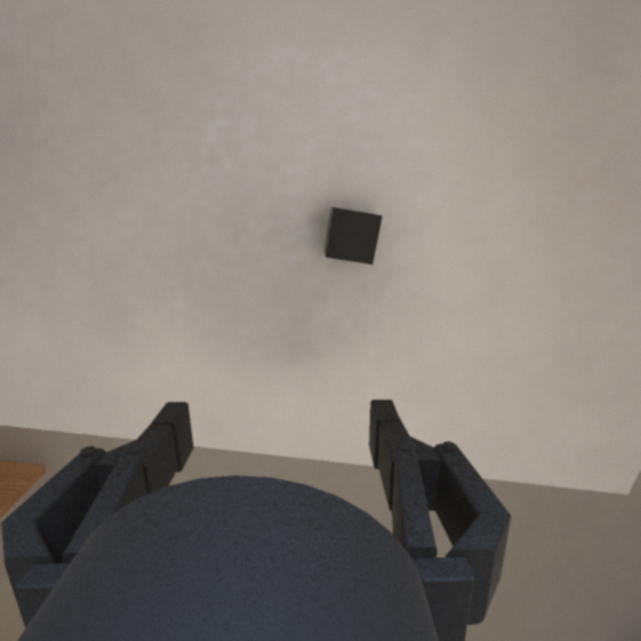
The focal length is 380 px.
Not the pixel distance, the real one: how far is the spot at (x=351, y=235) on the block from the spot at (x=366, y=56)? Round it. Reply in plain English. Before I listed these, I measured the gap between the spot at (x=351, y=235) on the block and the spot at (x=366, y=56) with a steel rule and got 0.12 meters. Straight-line distance, the spot at (x=351, y=235) on the block to the spot at (x=366, y=56): 0.12 meters.
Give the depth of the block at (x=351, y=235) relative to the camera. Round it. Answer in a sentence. The block at (x=351, y=235) sits 0.25 meters from the camera.
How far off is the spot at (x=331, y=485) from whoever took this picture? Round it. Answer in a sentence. In camera coordinates, the spot at (x=331, y=485) has a depth of 1.75 meters.
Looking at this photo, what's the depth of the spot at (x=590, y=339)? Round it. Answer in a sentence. The z-distance from the camera to the spot at (x=590, y=339) is 0.32 meters.
